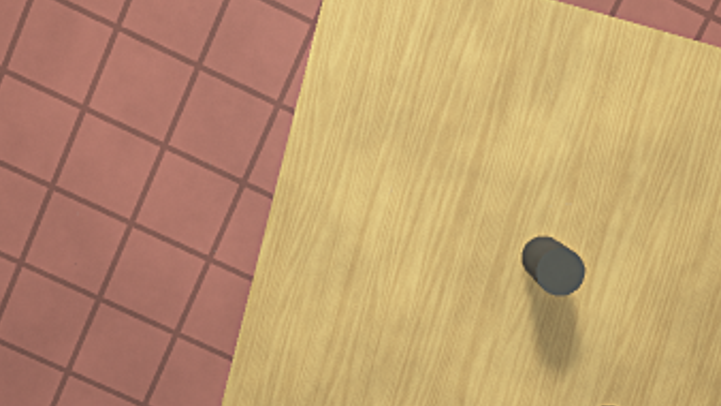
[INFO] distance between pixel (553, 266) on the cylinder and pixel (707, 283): 12 centimeters
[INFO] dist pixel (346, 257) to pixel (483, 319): 10 centimeters
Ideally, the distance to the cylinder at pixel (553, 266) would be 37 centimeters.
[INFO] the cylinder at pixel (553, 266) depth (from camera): 35 centimeters
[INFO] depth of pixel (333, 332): 41 centimeters
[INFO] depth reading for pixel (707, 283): 39 centimeters
